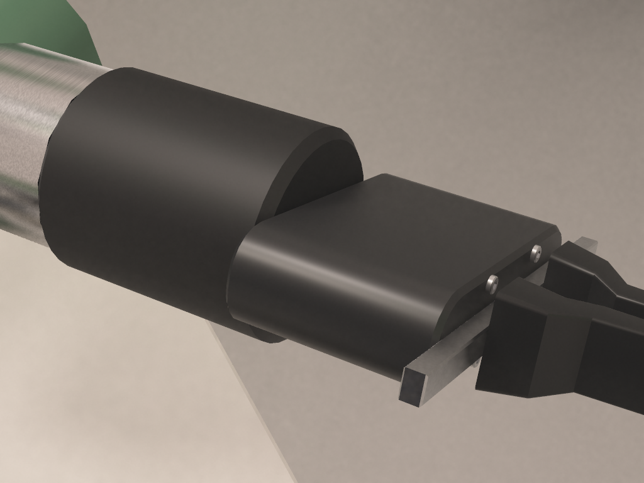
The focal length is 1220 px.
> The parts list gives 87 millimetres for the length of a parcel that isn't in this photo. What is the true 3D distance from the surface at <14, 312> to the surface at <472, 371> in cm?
About 92.3 centimeters
